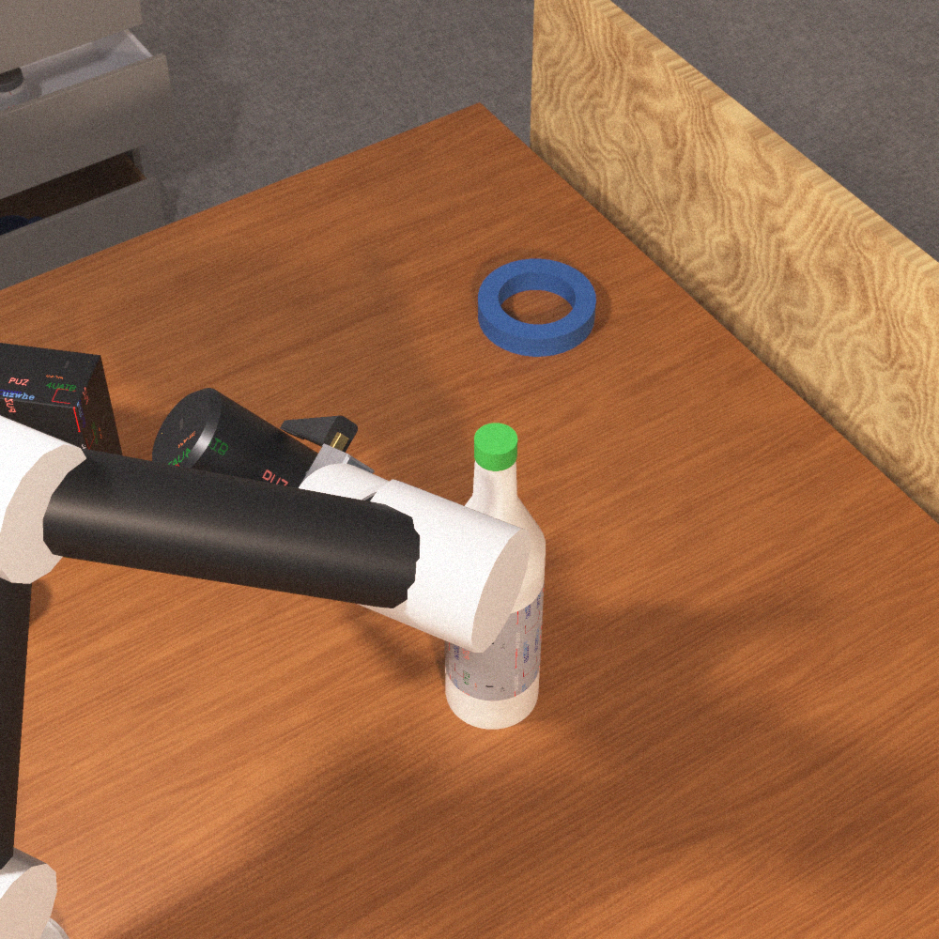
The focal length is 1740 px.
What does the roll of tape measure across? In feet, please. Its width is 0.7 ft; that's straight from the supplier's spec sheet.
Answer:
0.7 ft
